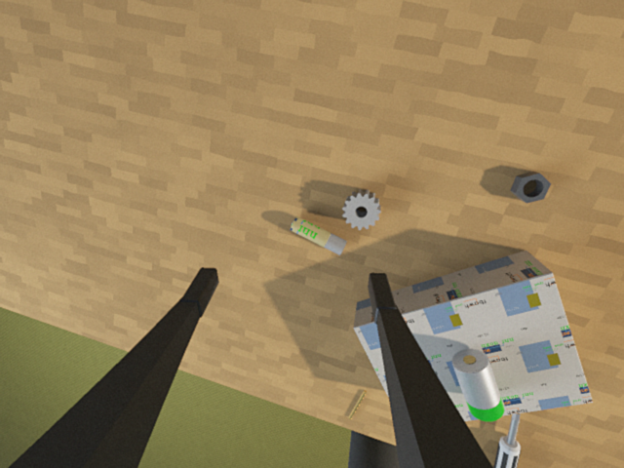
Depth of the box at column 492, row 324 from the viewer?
296mm

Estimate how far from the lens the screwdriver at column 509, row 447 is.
382mm

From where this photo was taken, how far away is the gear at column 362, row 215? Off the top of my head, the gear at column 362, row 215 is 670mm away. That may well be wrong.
326mm

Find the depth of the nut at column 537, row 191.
291mm

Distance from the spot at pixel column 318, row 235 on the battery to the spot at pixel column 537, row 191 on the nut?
220mm

